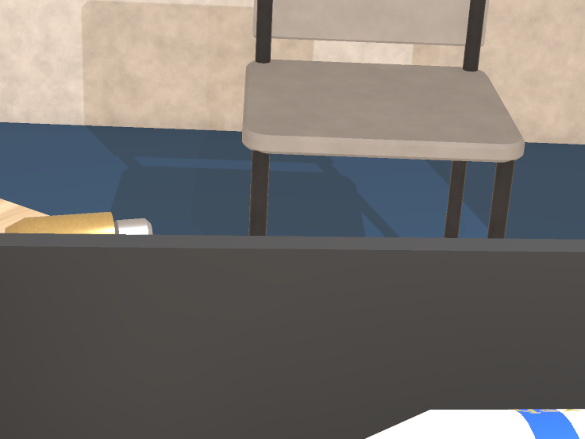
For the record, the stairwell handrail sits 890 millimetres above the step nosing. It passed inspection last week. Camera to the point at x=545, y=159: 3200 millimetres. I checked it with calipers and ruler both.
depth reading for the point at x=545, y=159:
3200 millimetres.
